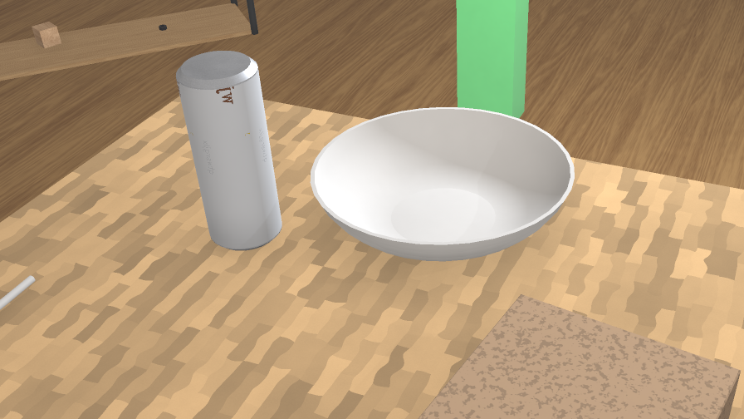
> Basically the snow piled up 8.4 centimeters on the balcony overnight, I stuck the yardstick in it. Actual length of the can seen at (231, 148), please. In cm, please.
14 centimeters.
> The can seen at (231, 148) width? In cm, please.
5 centimeters.
